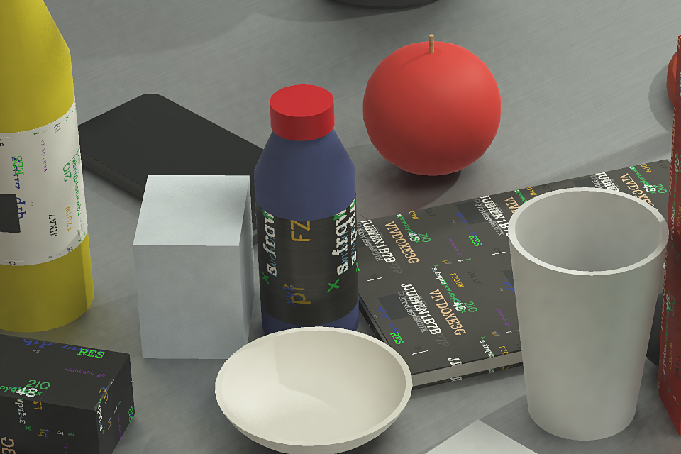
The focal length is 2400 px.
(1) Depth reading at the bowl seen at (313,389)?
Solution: Roughly 113.9 centimeters.
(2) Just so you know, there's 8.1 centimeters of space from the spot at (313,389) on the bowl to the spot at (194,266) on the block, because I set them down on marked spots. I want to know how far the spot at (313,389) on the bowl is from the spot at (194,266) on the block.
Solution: 8.1 centimeters.
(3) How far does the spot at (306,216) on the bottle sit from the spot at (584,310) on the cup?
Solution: Roughly 14.8 centimeters.
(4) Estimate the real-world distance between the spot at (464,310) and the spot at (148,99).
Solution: Roughly 27.4 centimeters.
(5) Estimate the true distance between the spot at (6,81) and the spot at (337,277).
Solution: Roughly 18.2 centimeters.
